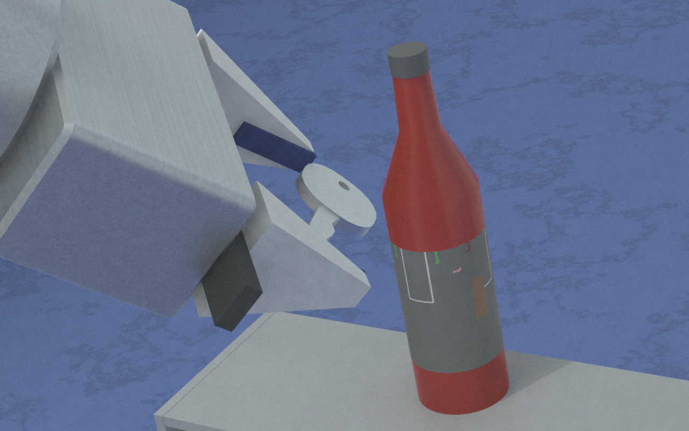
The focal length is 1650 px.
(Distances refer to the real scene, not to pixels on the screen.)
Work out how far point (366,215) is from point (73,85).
~122 millimeters
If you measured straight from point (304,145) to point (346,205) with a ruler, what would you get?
~23 millimeters
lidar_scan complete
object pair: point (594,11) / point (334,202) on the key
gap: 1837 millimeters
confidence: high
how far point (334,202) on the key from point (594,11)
1837 millimeters
